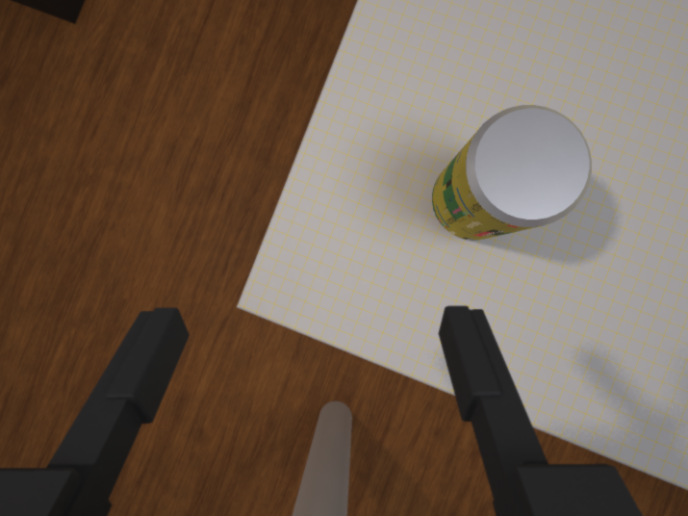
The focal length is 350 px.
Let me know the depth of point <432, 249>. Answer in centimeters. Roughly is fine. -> 32 centimetres
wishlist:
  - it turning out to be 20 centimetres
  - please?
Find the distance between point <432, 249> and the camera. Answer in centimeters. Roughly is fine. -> 32 centimetres
